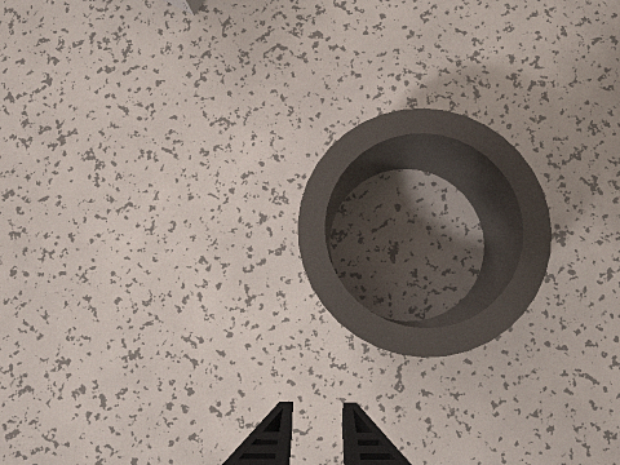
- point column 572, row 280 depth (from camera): 200 mm
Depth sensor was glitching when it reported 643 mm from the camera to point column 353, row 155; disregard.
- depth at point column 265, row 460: 83 mm
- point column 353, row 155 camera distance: 169 mm
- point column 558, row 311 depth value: 199 mm
